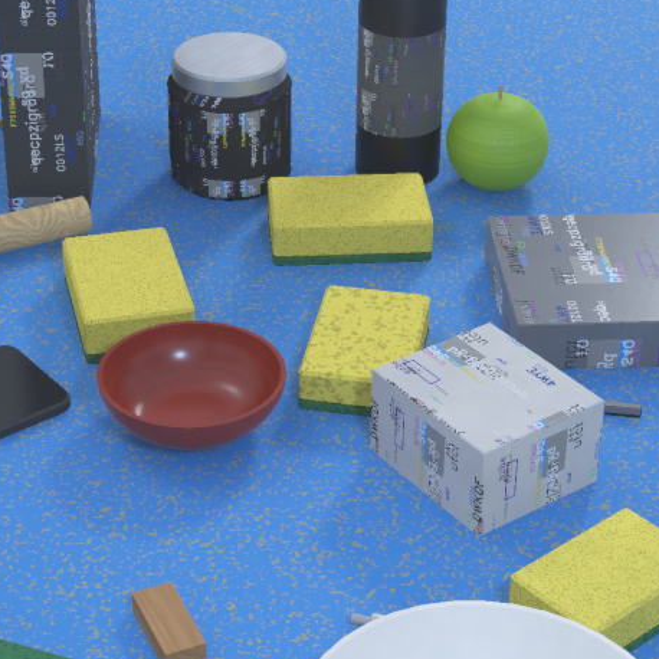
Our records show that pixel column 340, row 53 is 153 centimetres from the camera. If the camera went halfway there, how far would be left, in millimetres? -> 765 mm
